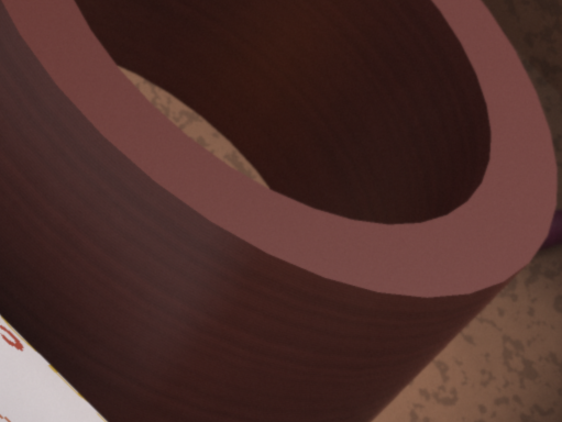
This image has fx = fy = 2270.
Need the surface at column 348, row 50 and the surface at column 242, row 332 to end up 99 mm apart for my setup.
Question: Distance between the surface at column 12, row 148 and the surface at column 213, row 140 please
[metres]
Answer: approx. 0.146 m

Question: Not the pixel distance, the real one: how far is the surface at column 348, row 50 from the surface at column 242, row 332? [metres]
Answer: approx. 0.082 m

